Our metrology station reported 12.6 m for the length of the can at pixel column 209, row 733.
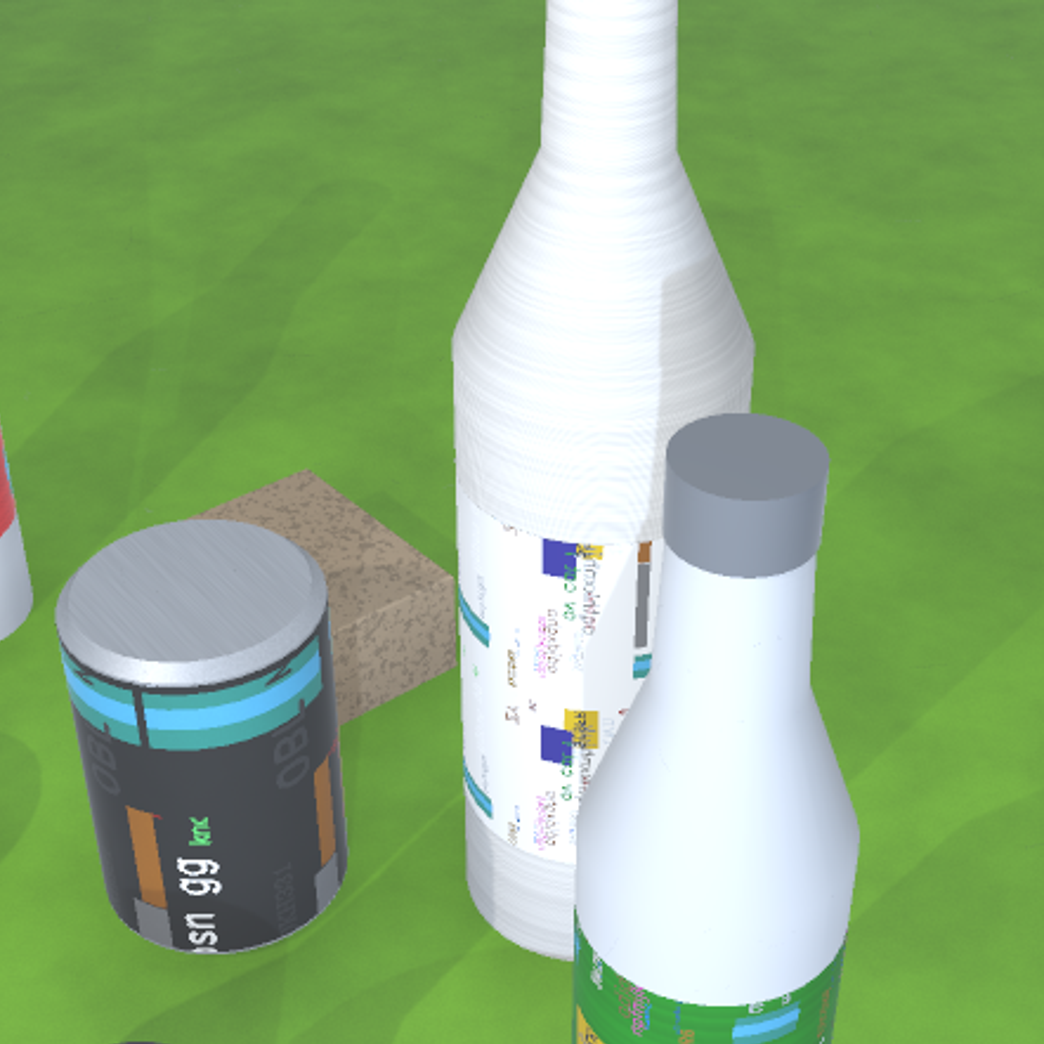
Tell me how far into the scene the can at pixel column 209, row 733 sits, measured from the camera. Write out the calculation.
12.6 m can't be right, so I'll go by the picture.
True size ≈ 12.6 cm
Endpoints: (185, 520), (220, 953)
Size in the image = sqrt((220 - 185)^2 + (953 - 520)^2) = 434 px
Focal length ≈ 1870 px
Distance from the camera = focal length * true size / size in the image = 1870 * 12.6 / 434 = 54.3 cm
